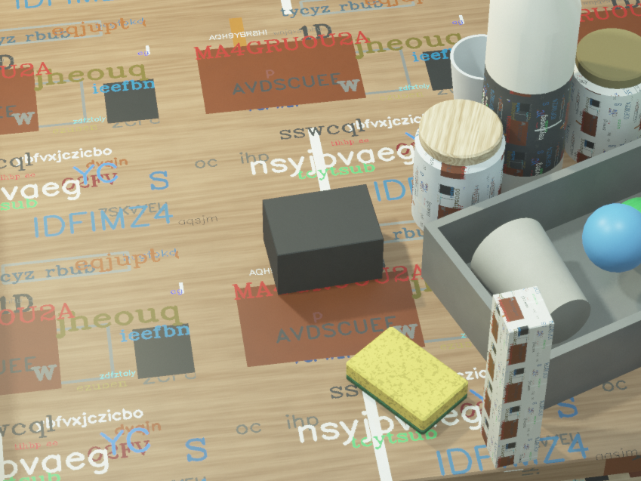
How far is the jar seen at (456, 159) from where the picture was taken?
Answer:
approximately 6.9 ft
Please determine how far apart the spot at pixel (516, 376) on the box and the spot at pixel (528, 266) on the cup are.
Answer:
approximately 0.6 ft
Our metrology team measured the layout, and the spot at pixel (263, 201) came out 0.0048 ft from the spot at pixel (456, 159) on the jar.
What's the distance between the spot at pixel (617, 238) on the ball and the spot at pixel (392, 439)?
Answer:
approximately 0.9 ft
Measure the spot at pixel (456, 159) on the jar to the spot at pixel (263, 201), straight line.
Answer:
That 0.0048 ft doesn't fit this picture. I'd estimate 0.6 ft.
